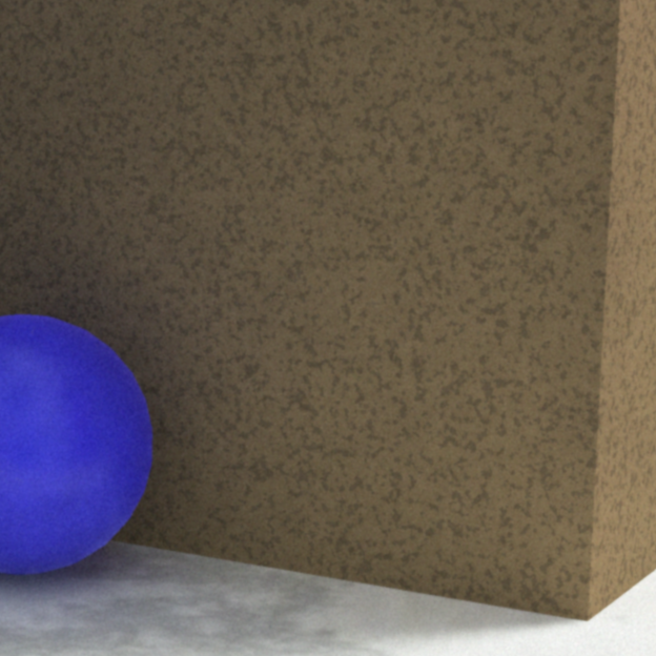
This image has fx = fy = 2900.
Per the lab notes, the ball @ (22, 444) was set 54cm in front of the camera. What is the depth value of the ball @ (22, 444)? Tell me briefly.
54cm from the camera.
